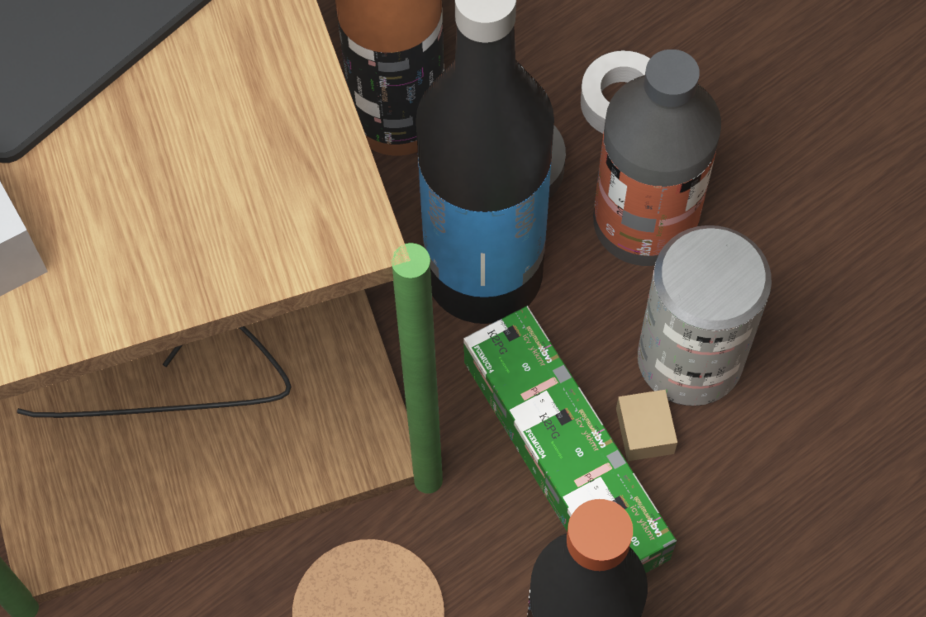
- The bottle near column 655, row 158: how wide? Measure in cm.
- 6.6 cm
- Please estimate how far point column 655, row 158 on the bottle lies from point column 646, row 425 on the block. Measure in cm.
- 16.4 cm
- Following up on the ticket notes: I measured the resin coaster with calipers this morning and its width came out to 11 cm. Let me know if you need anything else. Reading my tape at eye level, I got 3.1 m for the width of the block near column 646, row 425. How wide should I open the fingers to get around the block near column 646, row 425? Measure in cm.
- It looks closer to 3.1 cm, so I'd double-check that 3.1 m.
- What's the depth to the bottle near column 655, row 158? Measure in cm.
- 100.4 cm
